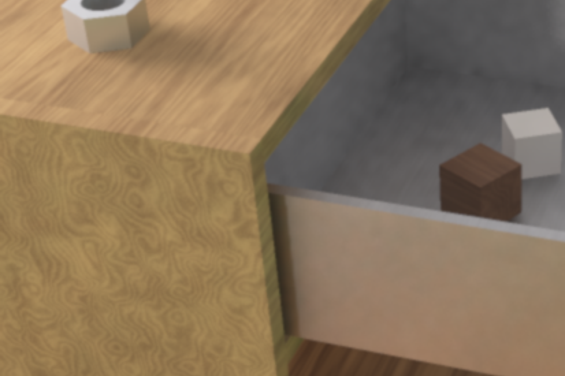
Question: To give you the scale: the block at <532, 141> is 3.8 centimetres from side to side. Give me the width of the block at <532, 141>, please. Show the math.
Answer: Actual size ≈ 3.8 cm (your figure)
No estimate is needed, so the answer is 3.8 cm.
